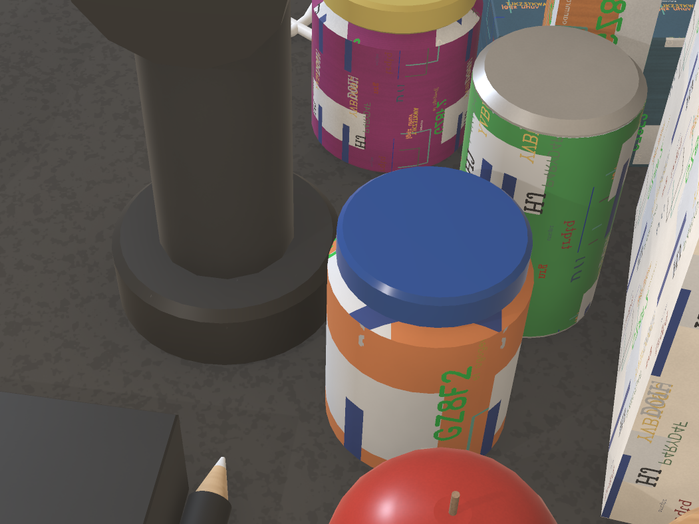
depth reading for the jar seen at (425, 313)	378 mm
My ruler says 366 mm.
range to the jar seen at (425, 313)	366 mm
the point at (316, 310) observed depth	470 mm
